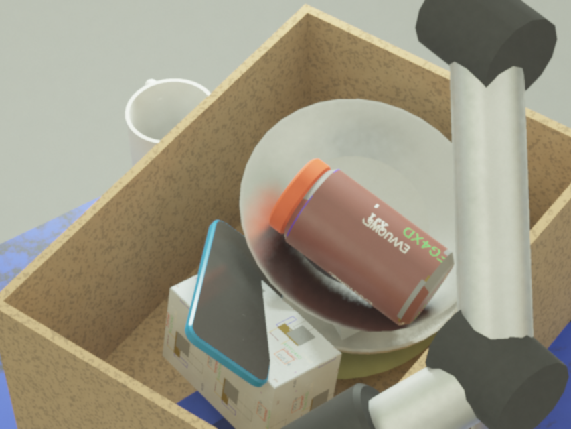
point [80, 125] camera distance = 2.9 meters
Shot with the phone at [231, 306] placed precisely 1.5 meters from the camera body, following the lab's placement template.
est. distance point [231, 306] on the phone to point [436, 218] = 0.2 meters
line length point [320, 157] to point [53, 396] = 0.3 meters
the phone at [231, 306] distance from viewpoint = 1.5 meters
